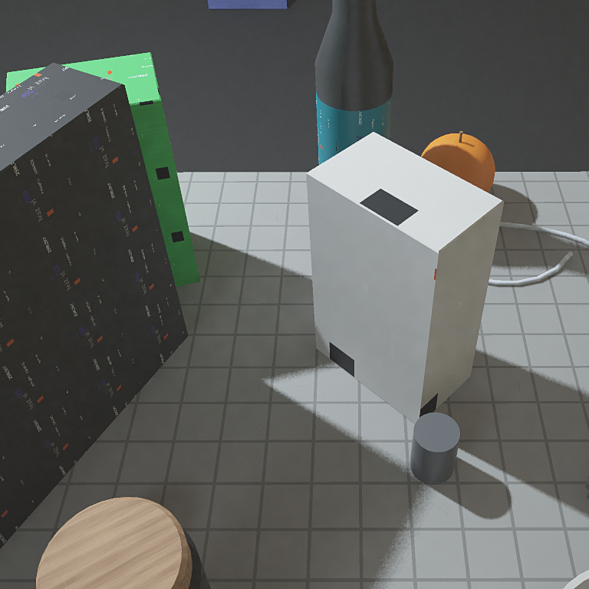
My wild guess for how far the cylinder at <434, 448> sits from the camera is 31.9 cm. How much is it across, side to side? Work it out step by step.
Depth ≈ 44.1 cm
Edges: (412, 446), (457, 451)
Span in the image = √((457 − 412)² + (451 − 446)²) = 45 px
Focal length ≈ 730 px
Actual span = depth × span in the image / focal length = 44.1 × 45 / 730 = 2.7 cm
